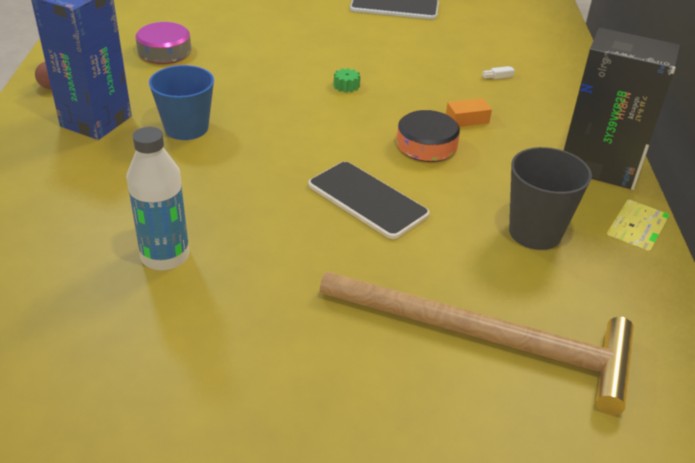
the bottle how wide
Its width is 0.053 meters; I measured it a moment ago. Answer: 0.053 meters wide.
